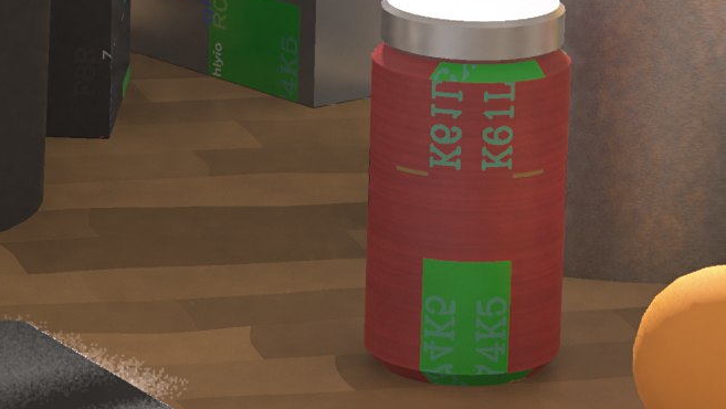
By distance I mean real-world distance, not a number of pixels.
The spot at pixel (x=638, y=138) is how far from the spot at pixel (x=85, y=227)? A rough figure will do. about 22 centimeters
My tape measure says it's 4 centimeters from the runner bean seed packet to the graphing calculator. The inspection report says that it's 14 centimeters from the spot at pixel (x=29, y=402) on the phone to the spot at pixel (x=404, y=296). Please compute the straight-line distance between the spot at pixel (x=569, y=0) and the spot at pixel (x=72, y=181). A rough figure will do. about 25 centimeters
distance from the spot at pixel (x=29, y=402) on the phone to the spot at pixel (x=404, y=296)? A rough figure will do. 14 centimeters
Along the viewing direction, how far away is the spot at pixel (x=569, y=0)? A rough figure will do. about 177 centimeters
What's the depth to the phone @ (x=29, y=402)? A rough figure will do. about 161 centimeters
